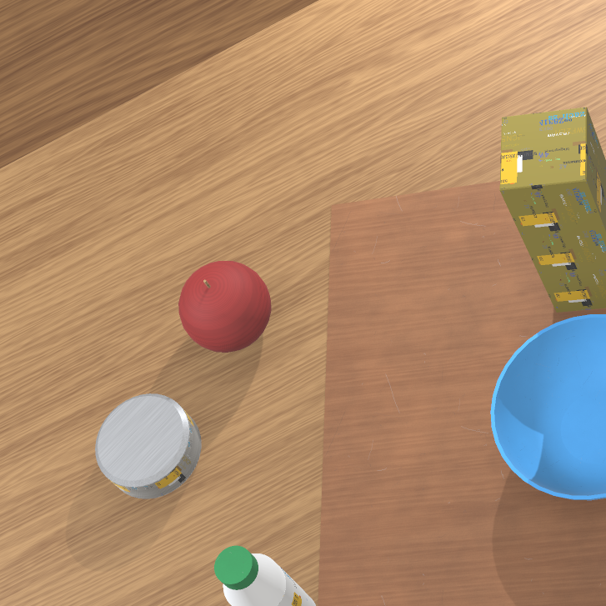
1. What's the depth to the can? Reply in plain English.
The z-distance from the camera to the can is 5 ft.
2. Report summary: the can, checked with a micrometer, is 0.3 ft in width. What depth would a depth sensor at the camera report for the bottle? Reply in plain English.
The z-distance from the camera to the bottle is 4.9 ft.
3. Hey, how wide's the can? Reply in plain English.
The width across the can works out to 0.3 ft.
